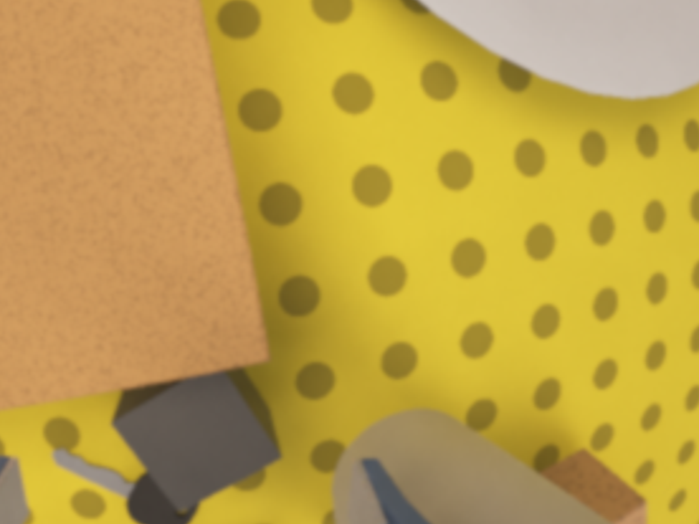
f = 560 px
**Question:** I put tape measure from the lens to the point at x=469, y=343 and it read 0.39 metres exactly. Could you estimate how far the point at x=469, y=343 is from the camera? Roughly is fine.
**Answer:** 0.39 metres

